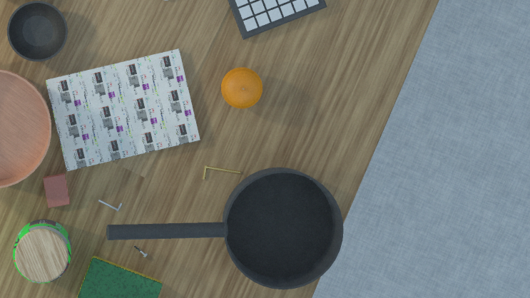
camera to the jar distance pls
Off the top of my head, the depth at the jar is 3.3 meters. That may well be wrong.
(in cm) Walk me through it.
Real size ≈ 7.9 cm
Edge pixels: (15, 244), (70, 258)
Apparent size = √((70 − 15)² + (258 − 244)²) = 57 px
Focal length ≈ 2240 px
Distance from the camera = focal length × real size / apparent size = 2240 × 7.9 / 57 = 310.5 cm
